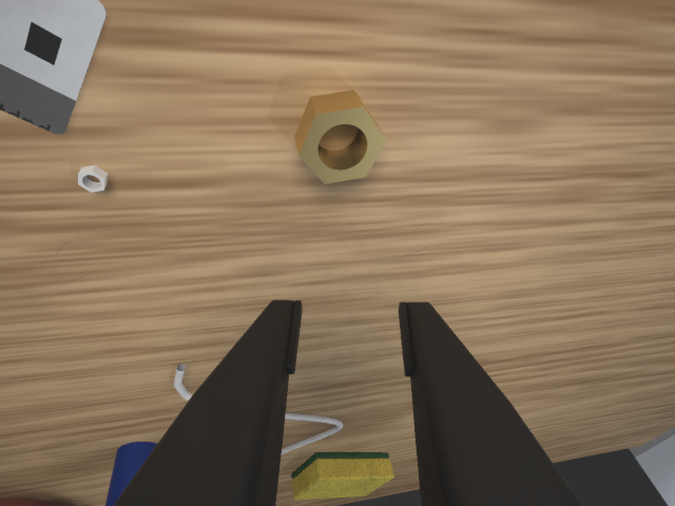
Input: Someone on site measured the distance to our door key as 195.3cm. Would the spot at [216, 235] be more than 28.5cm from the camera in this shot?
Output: No.
